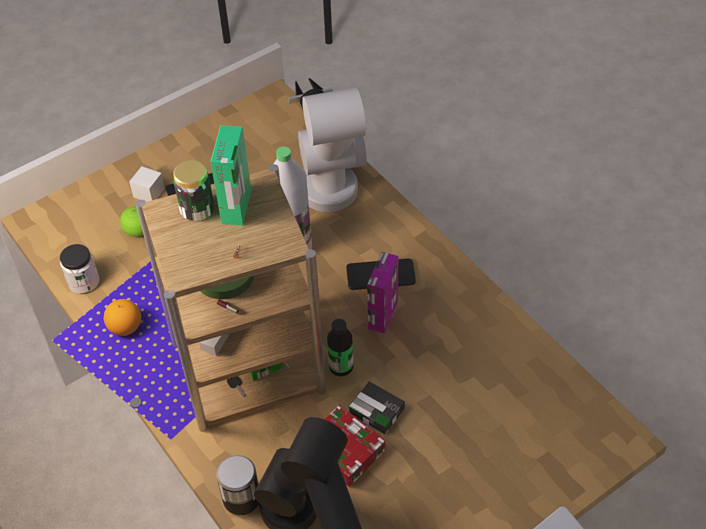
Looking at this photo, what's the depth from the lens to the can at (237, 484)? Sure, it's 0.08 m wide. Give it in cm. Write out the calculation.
True span ≈ 8.0 cm (as stated)
Opposite edges: (219, 489), (257, 481)
Span in pixels = √((257 - 219)² + (489 - 481)²) = 39 px
Focal length ≈ 1100 px
Distance from the camera = focal length · true span / span in pixels = 1100 · 8.0 / 39 = 225.6 cm
